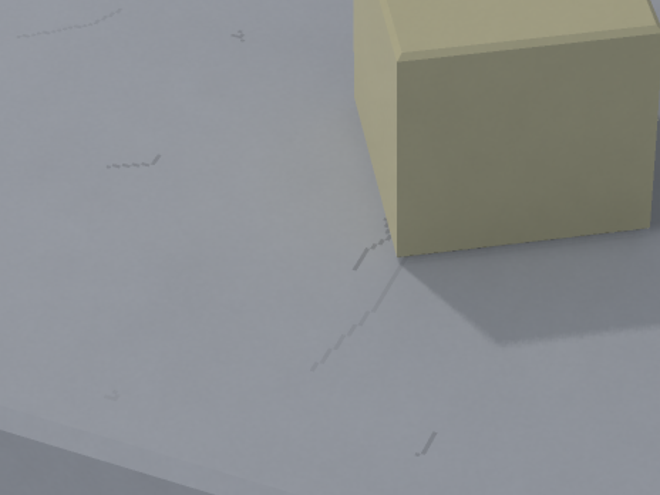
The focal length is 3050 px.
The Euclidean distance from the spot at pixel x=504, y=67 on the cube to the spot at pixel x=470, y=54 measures 5 millimeters.
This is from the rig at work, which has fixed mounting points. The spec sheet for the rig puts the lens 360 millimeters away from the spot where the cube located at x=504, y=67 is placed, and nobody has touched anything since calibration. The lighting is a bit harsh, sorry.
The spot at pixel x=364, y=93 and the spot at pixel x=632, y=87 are 40 millimeters apart.
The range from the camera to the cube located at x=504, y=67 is 360 millimeters.
